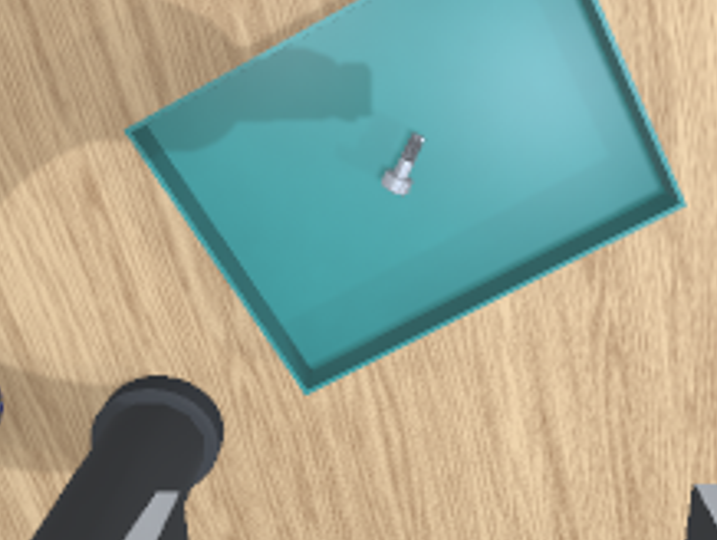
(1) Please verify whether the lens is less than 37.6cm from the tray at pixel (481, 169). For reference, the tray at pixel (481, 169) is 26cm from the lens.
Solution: yes
